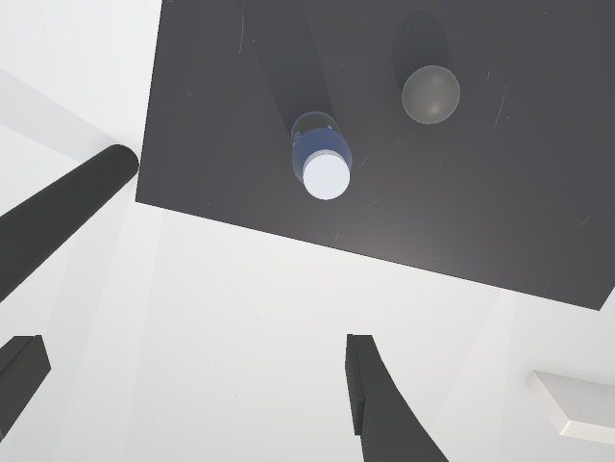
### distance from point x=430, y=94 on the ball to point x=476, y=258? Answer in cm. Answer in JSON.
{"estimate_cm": 19.2}

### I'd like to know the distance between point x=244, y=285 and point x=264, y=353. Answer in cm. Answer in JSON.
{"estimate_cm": 24.2}

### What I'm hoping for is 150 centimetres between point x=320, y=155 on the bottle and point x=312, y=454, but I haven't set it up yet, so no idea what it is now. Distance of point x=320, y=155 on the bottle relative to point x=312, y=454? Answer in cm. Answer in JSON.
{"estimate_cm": 148.4}

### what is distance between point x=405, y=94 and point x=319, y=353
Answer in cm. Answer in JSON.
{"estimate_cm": 110.1}

